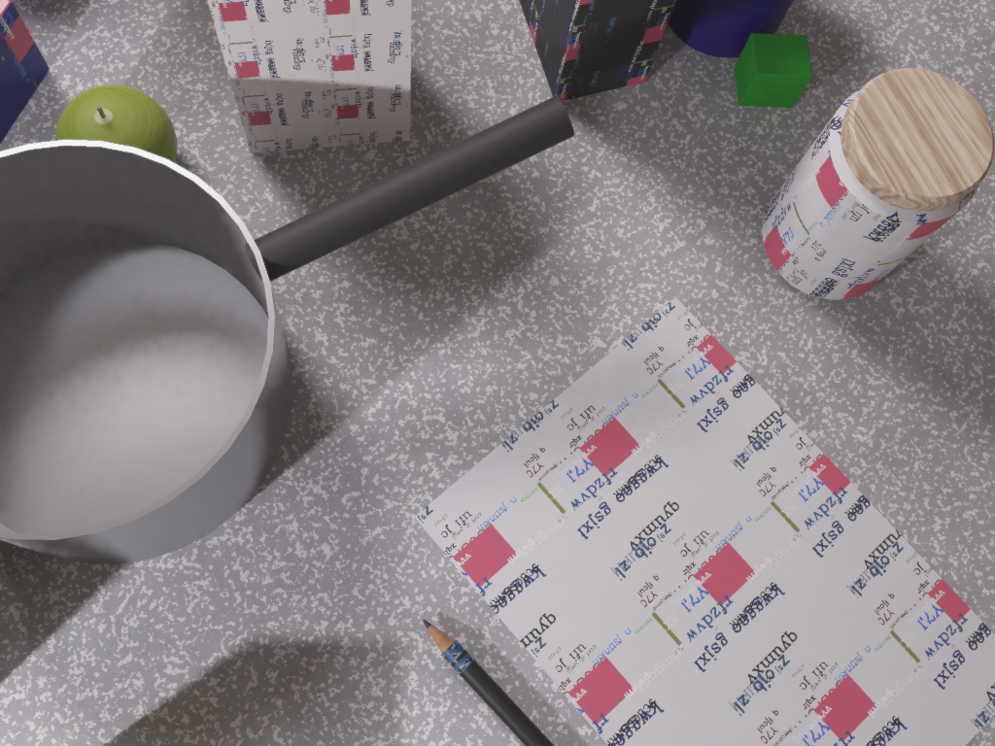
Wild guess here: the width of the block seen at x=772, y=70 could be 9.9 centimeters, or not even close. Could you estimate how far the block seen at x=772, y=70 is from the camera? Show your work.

Real span ≈ 4.9 cm
Edges: (735, 69), (810, 71)
Apparent span = √((810 − 735)² + (71 − 69)²) = 75 px
Focal length ≈ 1080 px
Depth = focal length × real span / apparent span = 1080 × 4.9 / 75 = 70.6 cm
